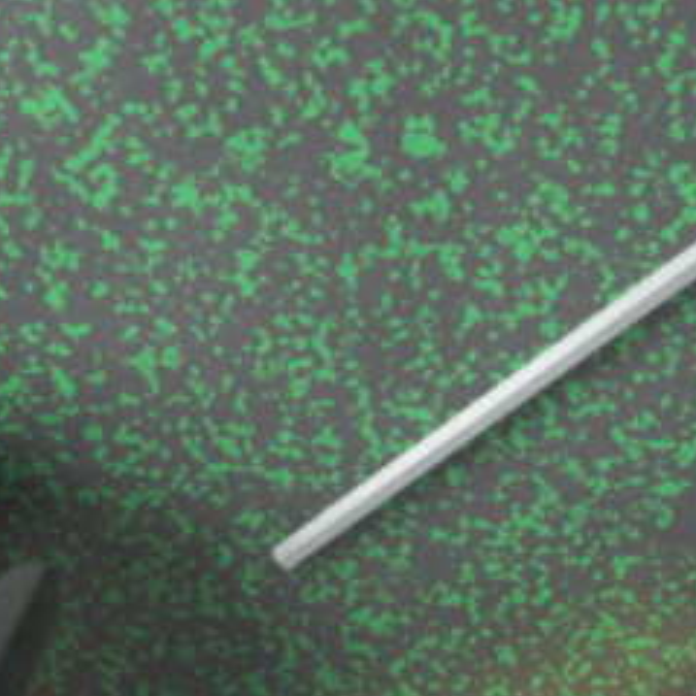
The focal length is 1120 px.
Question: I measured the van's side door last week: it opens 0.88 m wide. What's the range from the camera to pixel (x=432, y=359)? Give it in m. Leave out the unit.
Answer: 0.15

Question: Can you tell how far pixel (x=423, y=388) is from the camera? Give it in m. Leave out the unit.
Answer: 0.153

